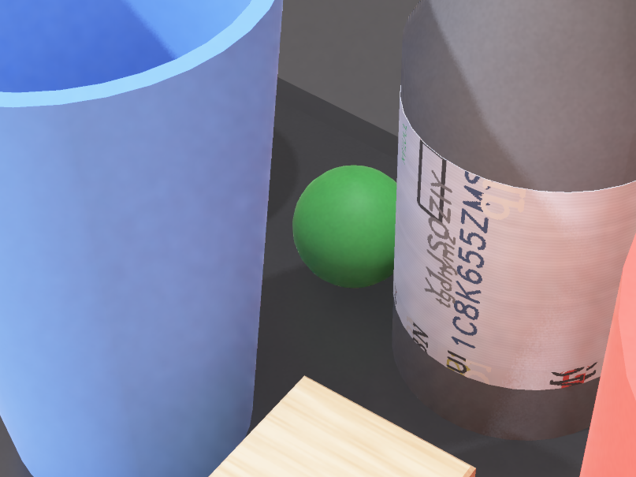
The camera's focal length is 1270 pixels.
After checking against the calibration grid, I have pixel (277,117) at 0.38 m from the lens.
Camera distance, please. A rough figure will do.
Depth: 0.38 m.
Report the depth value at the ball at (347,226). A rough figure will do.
The camera is 0.31 m from the ball at (347,226).
